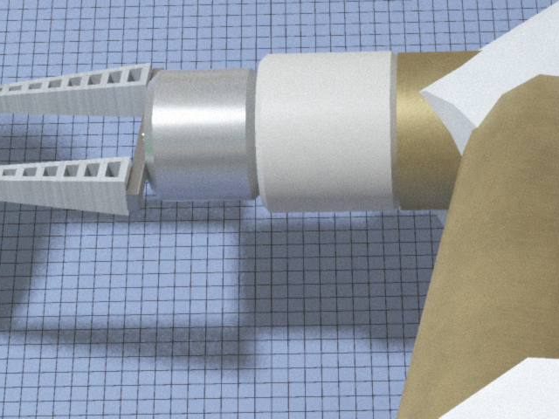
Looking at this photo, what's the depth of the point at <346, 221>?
~108.8 centimetres.

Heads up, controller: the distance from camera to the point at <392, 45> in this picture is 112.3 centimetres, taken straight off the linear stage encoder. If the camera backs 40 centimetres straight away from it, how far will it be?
152.3 centimetres.

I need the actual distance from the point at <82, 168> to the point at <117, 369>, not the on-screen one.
~14.5 centimetres.

